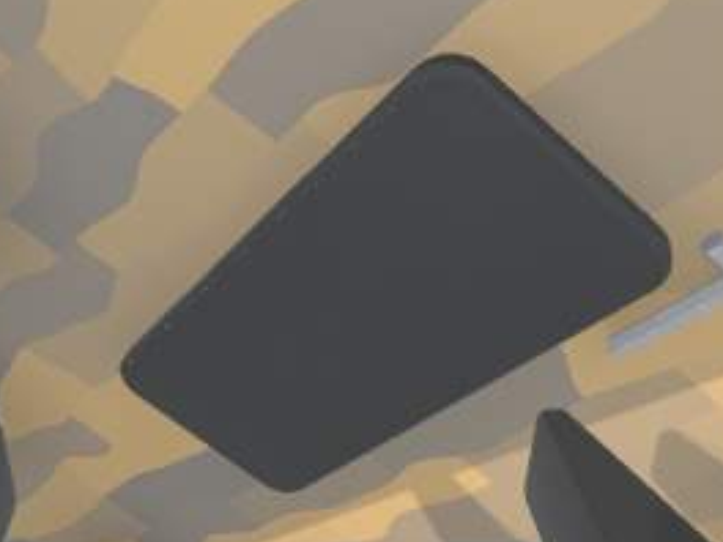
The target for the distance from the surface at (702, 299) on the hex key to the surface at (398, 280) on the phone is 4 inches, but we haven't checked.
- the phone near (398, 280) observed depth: 8 inches
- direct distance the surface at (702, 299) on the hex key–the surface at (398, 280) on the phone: 3 inches
